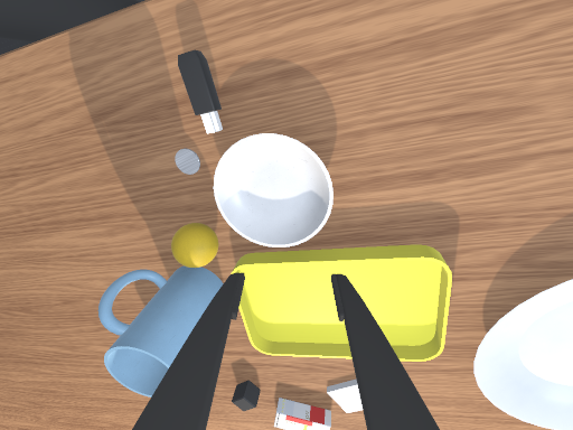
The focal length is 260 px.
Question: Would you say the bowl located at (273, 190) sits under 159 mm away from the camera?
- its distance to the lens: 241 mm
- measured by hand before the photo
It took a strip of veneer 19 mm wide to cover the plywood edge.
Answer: No

